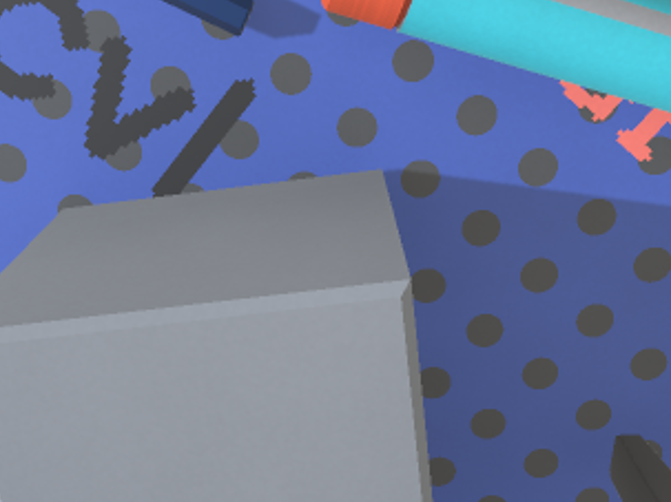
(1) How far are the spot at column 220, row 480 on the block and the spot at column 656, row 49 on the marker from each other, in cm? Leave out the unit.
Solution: 7.7
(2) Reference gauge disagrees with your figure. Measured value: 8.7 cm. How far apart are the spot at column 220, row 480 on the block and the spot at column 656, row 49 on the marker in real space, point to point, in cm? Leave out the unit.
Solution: 8.7
